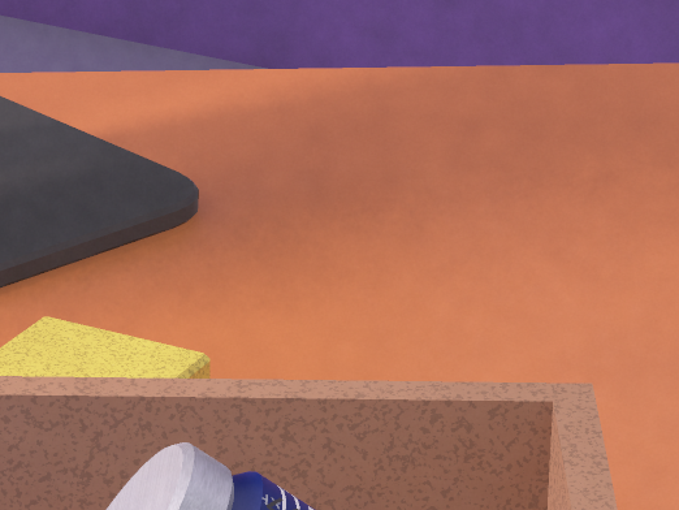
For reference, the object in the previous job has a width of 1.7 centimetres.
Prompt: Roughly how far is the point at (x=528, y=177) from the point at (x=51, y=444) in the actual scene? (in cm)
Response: 40.8 centimetres

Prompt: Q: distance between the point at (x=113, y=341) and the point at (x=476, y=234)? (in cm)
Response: 22.6 centimetres

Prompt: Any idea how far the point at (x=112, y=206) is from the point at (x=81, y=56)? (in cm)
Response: 249 centimetres

